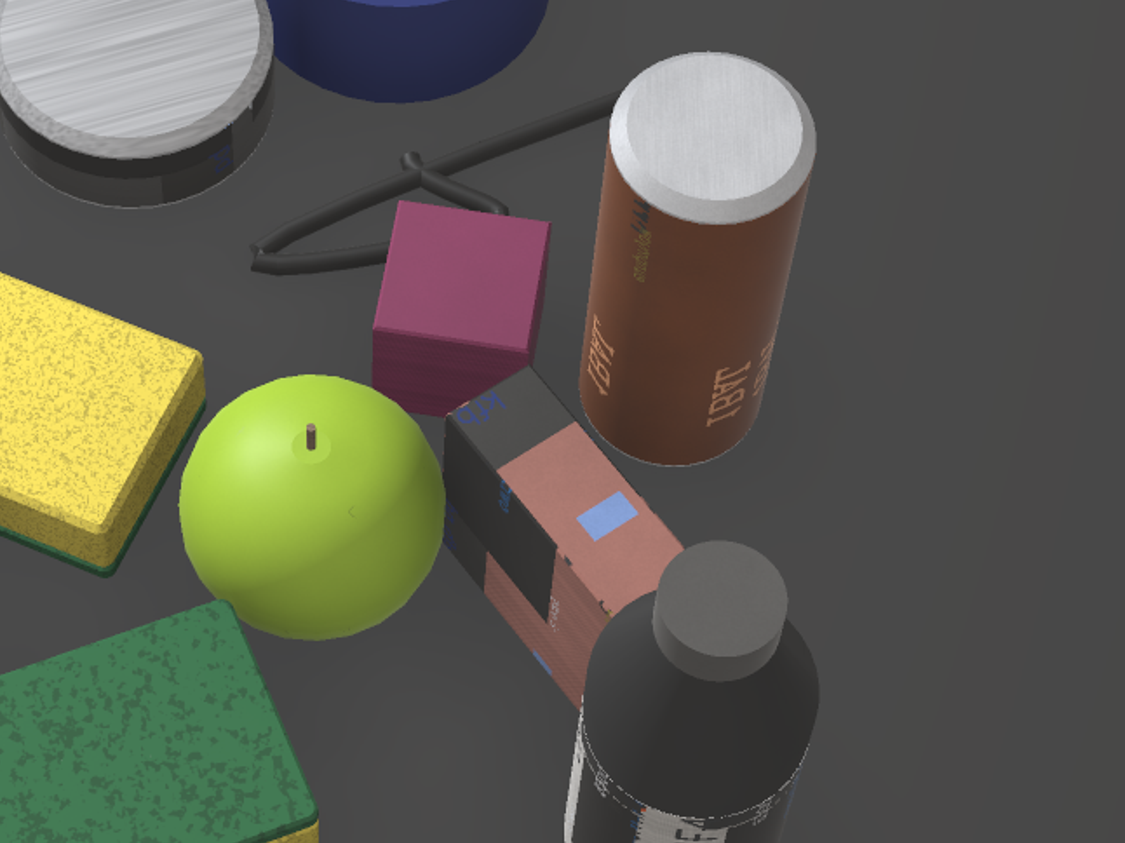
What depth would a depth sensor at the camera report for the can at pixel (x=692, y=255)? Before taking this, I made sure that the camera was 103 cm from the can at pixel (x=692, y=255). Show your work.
Depth = 103.0 cm (as stated)
There's nothing to calculate: the depth is 103.0 cm.
